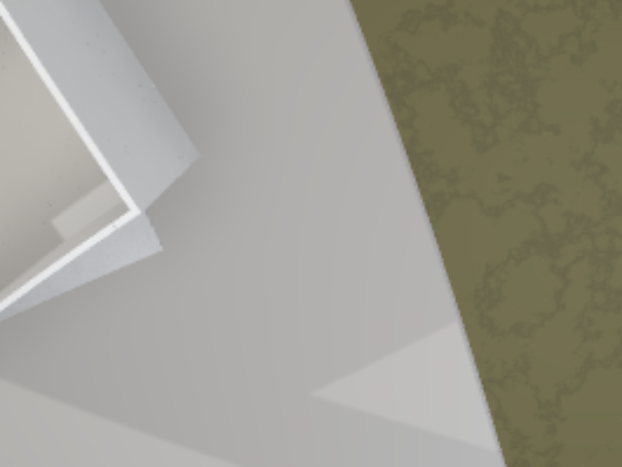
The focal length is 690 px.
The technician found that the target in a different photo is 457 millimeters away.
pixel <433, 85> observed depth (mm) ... 946
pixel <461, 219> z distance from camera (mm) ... 1001
